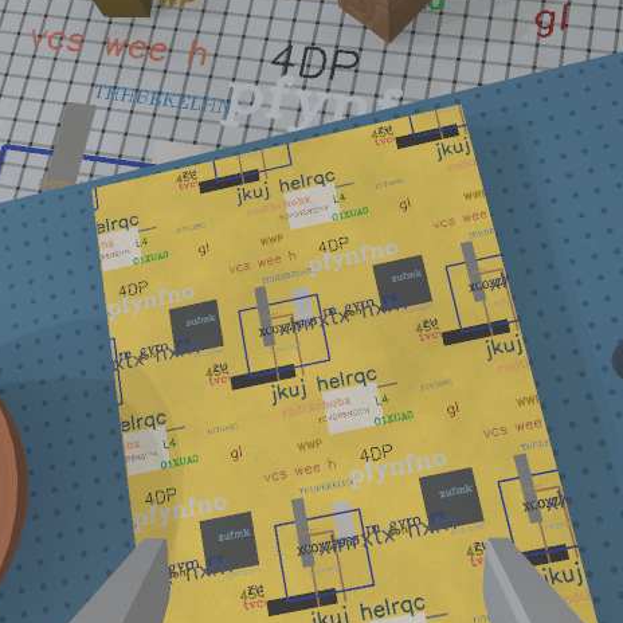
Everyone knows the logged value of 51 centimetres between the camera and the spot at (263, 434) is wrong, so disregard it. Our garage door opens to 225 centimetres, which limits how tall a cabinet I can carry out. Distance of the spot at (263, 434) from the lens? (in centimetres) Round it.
That's 26 centimetres.
